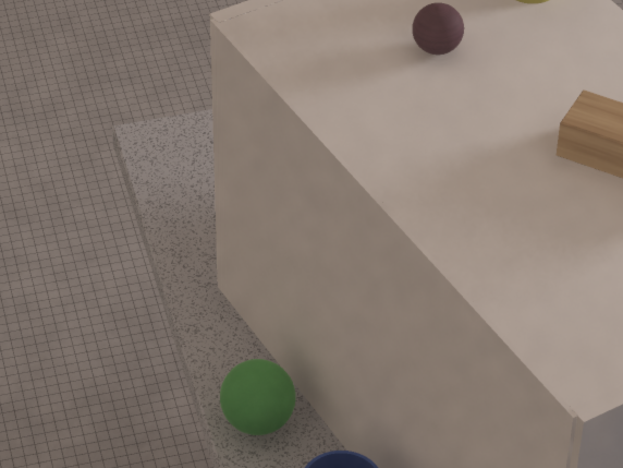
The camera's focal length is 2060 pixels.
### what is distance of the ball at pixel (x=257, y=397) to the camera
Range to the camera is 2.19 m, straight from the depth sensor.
2.19 m

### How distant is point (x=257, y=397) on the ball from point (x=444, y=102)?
0.39 m

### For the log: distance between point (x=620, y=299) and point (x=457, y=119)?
0.28 m

